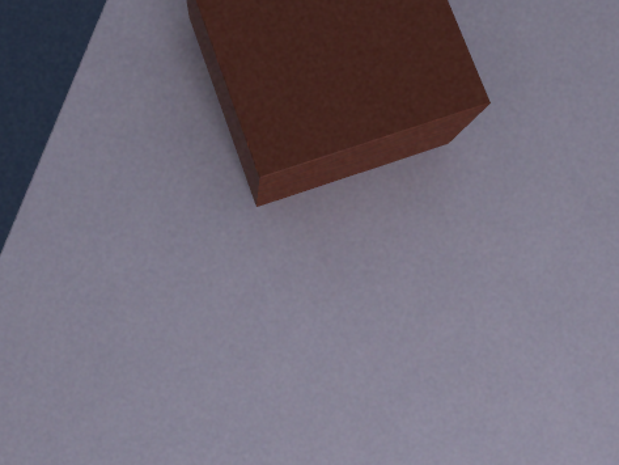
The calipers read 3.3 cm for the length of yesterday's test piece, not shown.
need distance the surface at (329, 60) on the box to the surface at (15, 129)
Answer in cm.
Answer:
About 88.2 cm, straight-line.
